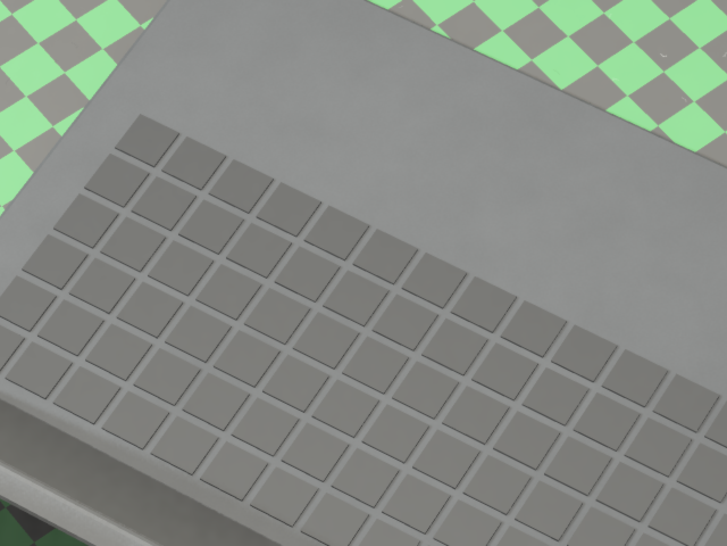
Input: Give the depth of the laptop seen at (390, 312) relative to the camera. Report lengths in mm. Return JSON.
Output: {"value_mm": 1199}
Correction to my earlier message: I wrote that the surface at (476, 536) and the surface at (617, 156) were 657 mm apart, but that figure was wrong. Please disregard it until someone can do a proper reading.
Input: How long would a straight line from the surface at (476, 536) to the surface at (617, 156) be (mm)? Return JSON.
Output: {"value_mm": 155}
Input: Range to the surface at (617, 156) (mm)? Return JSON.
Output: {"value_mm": 1231}
